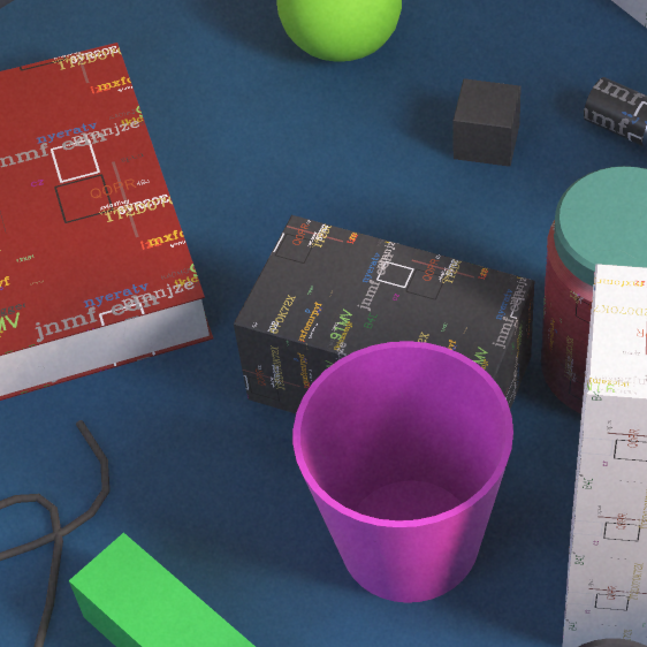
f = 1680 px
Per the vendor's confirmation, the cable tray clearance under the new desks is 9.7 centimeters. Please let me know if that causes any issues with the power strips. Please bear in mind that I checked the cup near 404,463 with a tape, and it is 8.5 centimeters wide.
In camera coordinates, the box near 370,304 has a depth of 75.2 centimeters.
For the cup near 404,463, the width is 8.5 centimeters.
